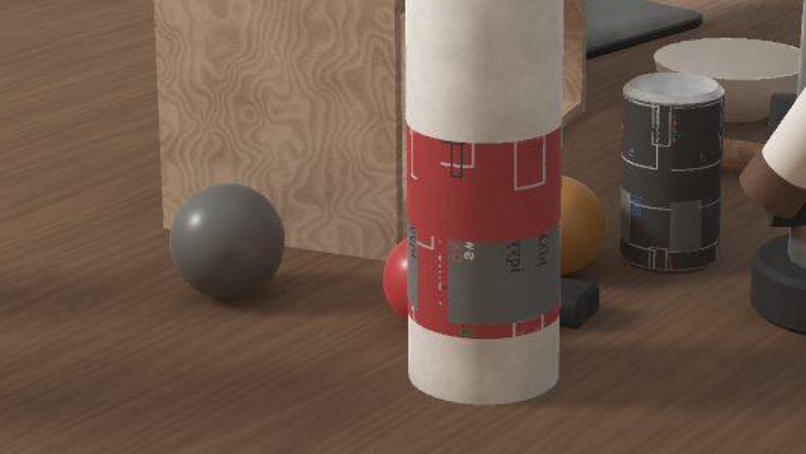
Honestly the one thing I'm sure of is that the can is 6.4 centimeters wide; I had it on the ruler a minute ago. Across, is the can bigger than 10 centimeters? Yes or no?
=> No.
